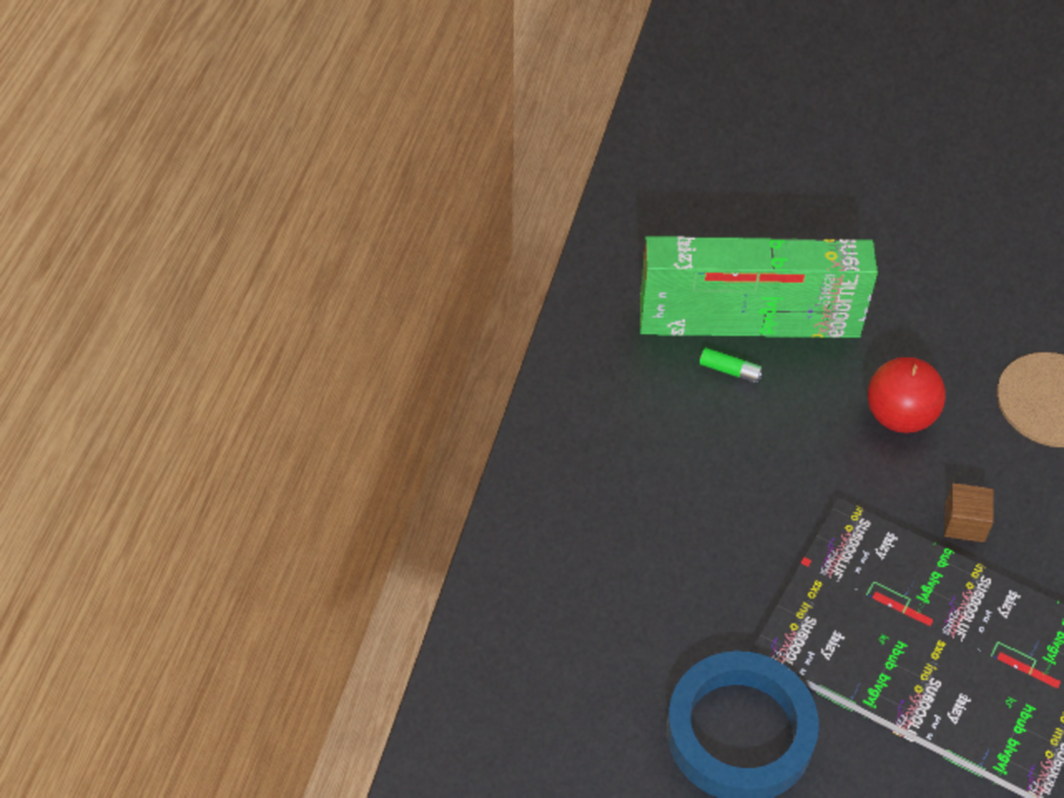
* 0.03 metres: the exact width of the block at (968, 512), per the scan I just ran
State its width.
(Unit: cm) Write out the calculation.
Physical span = 3.0 cm (from the question)
No estimate is needed, so the answer is 3.0 cm.
